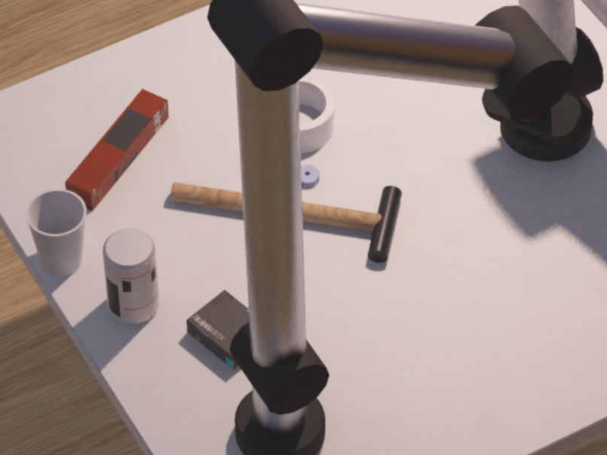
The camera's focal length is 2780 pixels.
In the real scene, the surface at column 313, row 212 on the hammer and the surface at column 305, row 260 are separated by 0.2 feet, point to point.
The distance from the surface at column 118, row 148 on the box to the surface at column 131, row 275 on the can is 0.9 feet.
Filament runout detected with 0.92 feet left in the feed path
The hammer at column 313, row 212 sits 12 feet from the camera.
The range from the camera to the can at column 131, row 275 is 11.4 feet.
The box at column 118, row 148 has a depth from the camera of 12.1 feet.
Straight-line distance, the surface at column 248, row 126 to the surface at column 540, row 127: 1.3 feet.
